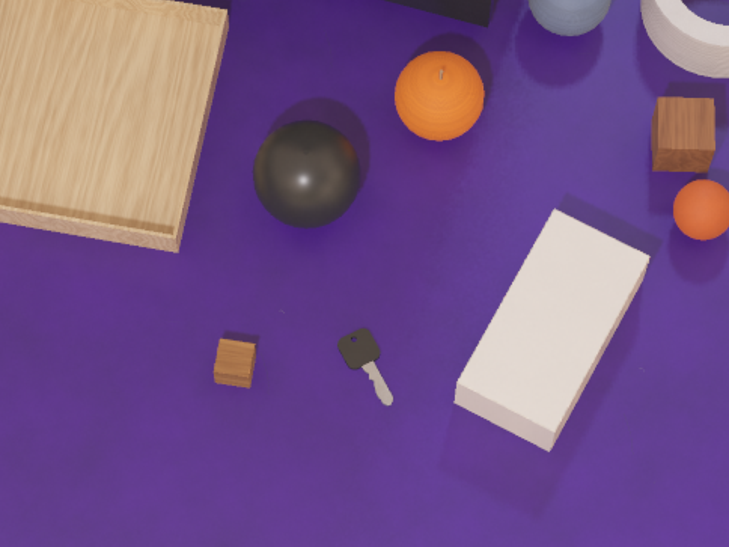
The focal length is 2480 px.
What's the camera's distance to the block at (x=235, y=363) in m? Approx. 1.6 m
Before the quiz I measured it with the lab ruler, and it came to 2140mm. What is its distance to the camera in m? 2.14 m
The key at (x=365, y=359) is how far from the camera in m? Approx. 2.17 m
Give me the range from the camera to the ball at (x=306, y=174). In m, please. Approx. 2.14 m
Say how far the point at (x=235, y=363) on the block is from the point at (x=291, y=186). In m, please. Approx. 0.16 m
